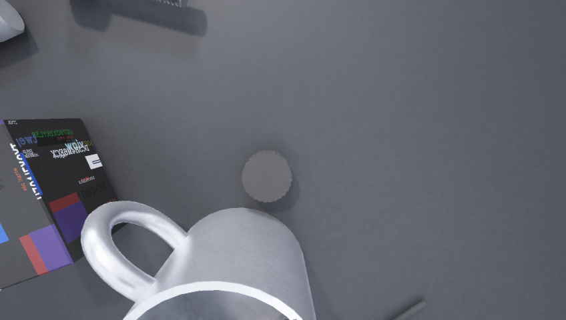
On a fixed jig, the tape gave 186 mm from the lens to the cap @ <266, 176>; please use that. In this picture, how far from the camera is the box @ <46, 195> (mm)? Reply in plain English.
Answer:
The depth of the box @ <46, 195> is 146 mm.
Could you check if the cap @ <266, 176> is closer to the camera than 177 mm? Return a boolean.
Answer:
False
